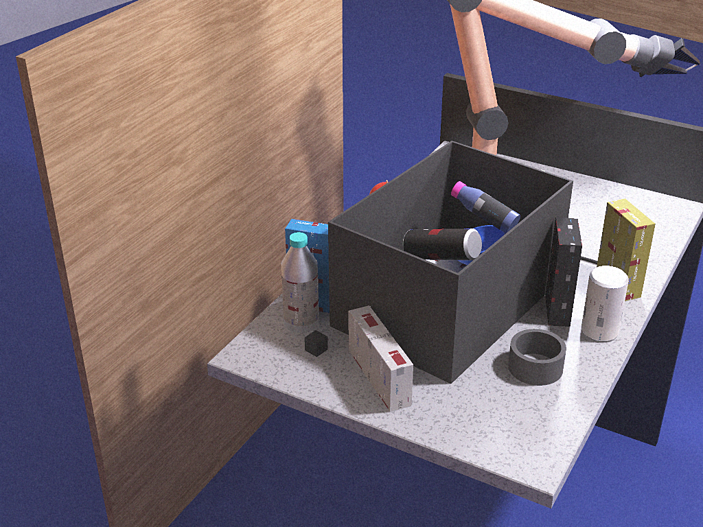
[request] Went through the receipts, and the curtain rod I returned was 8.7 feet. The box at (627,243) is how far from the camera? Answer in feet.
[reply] Approximately 5.9 feet.
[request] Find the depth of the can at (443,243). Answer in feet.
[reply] I'd estimate 5.5 feet.
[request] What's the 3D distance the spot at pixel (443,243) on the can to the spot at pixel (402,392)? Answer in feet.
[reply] Around 0.9 feet.
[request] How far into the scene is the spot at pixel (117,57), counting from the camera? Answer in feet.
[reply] 5.7 feet from the camera.
